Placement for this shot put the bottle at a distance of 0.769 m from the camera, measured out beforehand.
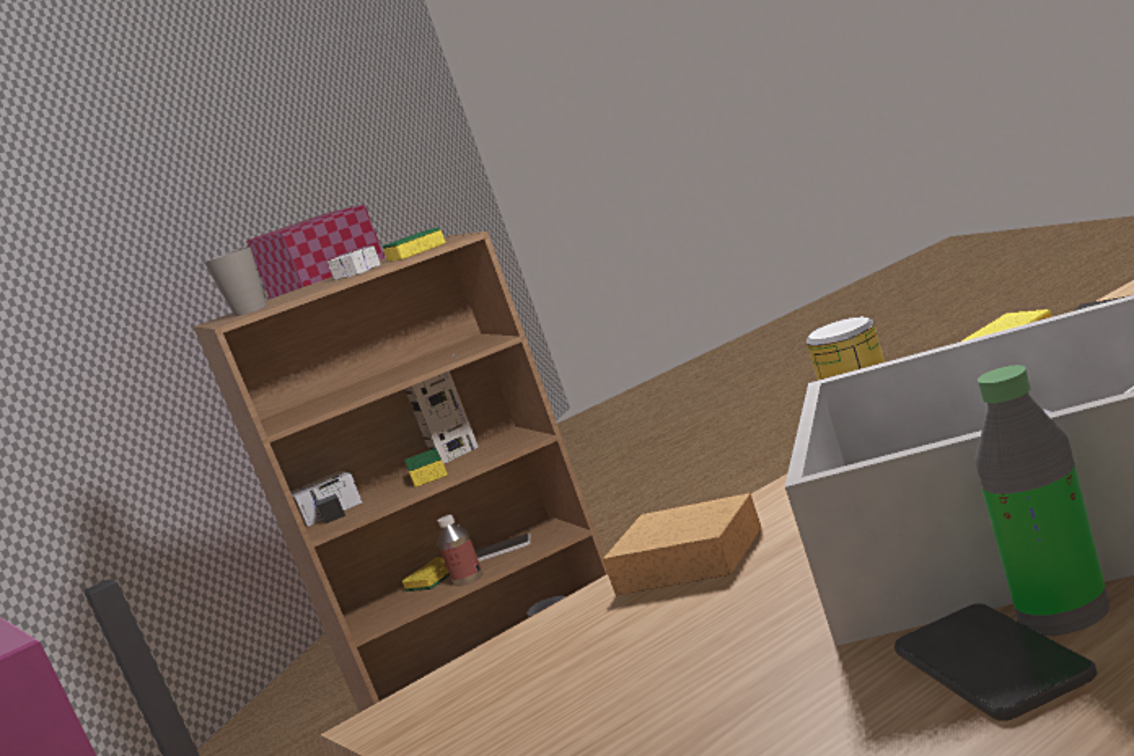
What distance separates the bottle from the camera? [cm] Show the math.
Depth = 76.9 cm, as given
No estimate is needed, so the answer is 76.9 cm.
